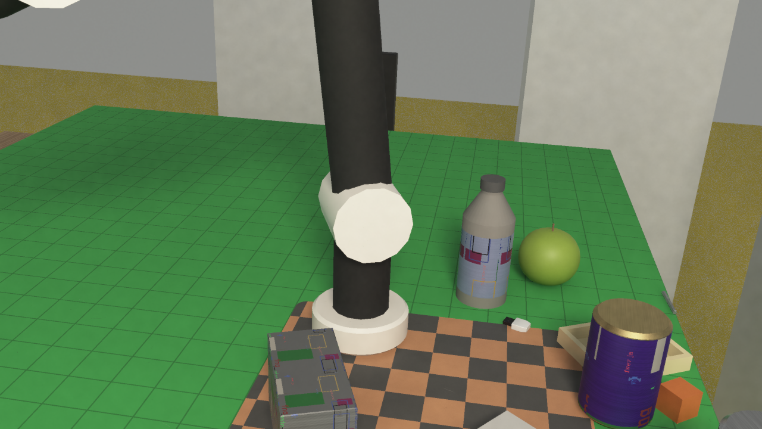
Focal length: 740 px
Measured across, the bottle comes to 63 millimetres.
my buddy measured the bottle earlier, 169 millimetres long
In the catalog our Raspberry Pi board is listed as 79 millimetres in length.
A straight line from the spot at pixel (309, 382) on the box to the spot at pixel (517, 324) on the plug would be 331 millimetres long.
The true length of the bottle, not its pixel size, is 169 millimetres.
